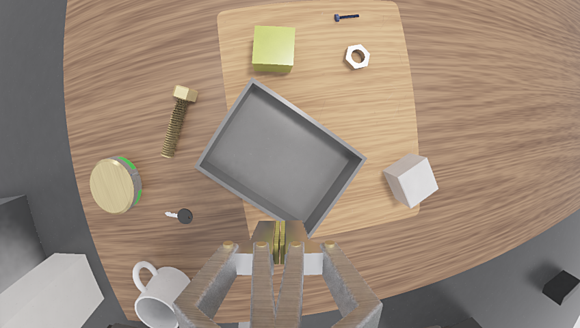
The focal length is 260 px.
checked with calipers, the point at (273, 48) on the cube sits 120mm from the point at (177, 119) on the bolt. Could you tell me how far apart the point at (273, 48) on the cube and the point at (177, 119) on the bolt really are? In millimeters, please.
120

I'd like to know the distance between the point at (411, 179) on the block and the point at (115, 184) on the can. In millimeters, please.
319

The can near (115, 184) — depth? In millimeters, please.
243

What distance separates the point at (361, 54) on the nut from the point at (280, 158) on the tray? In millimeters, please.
145

